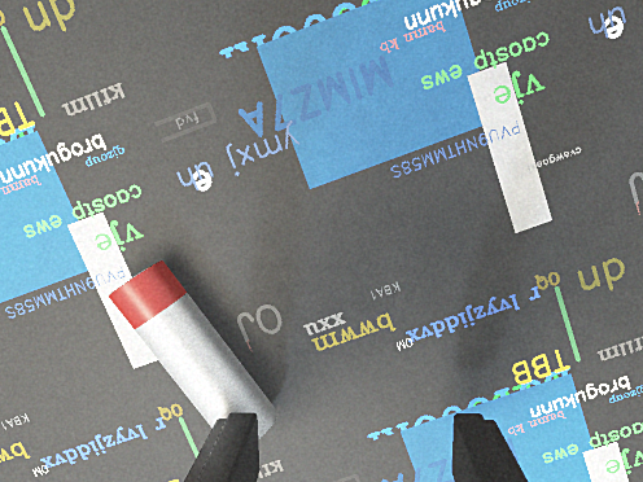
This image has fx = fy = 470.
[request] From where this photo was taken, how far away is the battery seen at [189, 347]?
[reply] around 0.159 metres
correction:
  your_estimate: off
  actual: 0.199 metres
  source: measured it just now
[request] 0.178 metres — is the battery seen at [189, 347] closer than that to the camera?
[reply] no
